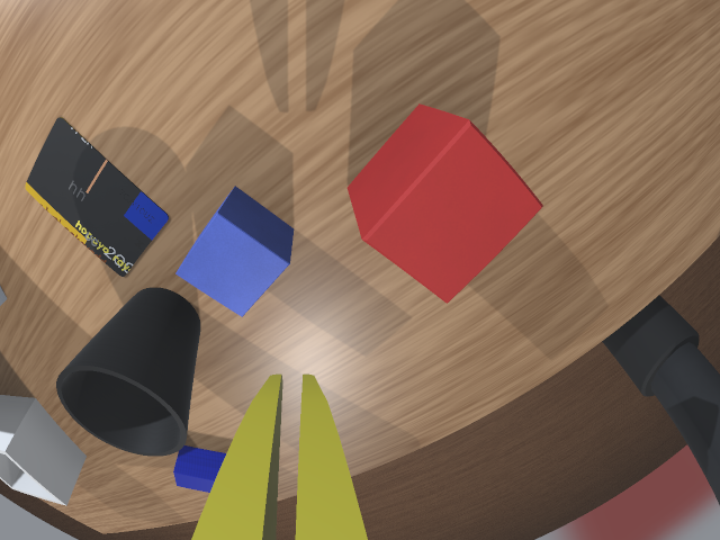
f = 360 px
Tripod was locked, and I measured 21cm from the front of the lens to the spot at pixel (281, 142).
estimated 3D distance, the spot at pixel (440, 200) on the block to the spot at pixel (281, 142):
11cm
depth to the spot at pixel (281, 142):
21cm
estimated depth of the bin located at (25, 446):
27cm
